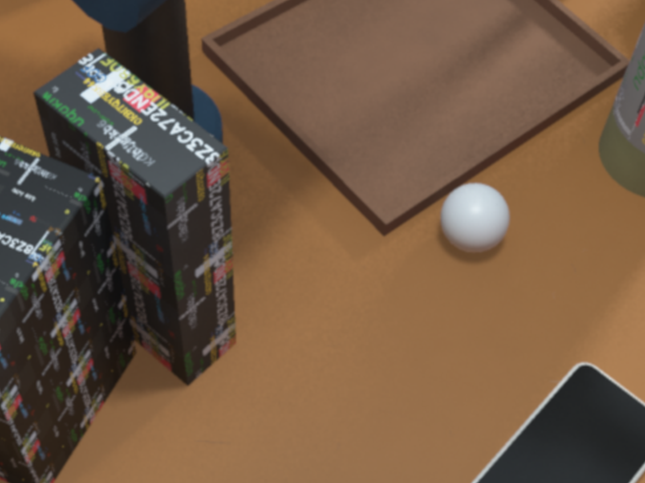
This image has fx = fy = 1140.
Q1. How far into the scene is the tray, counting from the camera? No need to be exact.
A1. The camera is separated from the tray by 79 cm.

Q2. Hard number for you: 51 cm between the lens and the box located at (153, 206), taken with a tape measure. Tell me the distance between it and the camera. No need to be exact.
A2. The box located at (153, 206) sits 51 cm from the camera.

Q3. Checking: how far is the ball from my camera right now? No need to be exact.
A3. The depth of the ball is 69 cm.

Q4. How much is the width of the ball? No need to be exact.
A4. In reality, the ball is 4 cm wide.

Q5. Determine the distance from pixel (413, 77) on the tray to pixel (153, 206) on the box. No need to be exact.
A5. The straight-line distance between pixel (413, 77) on the tray and pixel (153, 206) on the box is 32 cm.

